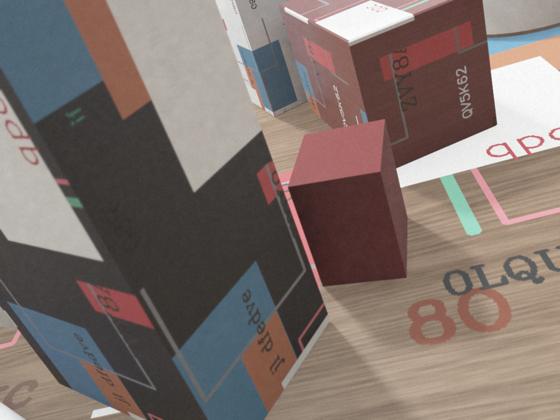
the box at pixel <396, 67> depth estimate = 27.1 centimeters
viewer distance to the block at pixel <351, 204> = 21.2 centimeters
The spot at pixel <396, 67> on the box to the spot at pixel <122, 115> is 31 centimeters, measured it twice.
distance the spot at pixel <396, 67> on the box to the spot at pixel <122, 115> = 31 centimeters
